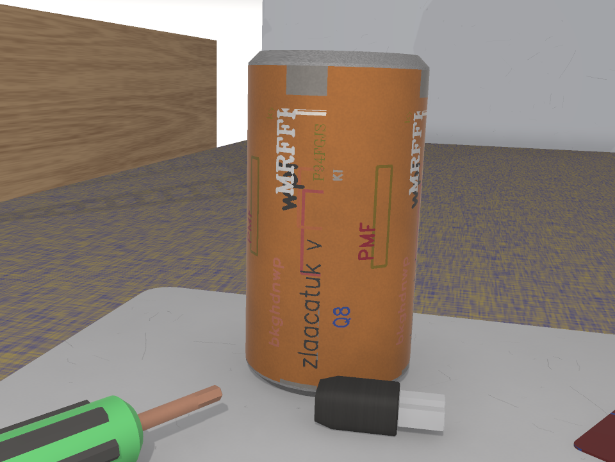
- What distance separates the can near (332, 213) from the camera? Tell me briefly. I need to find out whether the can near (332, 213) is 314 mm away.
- Roughly 223 mm.
